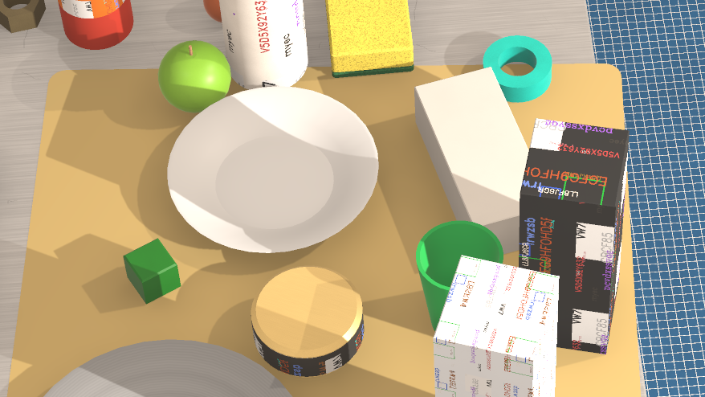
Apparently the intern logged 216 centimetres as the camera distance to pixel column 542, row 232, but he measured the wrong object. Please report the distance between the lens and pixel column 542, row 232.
About 172 centimetres from the camera.
